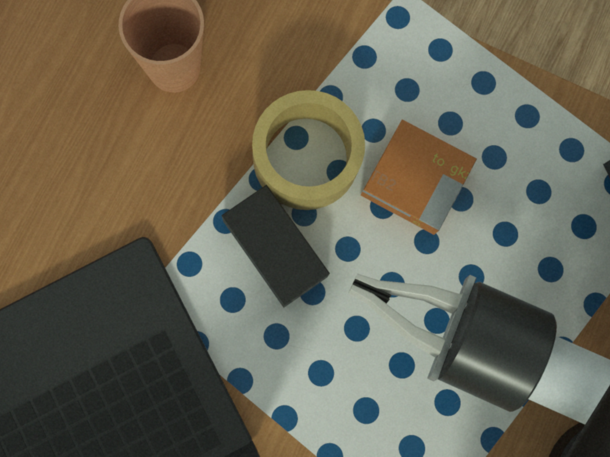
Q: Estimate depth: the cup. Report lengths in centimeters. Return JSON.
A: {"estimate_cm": 80}
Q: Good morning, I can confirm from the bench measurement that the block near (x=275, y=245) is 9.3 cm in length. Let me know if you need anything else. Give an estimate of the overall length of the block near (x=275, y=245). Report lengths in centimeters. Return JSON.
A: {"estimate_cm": 9.3}
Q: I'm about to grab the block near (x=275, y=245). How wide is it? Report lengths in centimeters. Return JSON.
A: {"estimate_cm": 4.8}
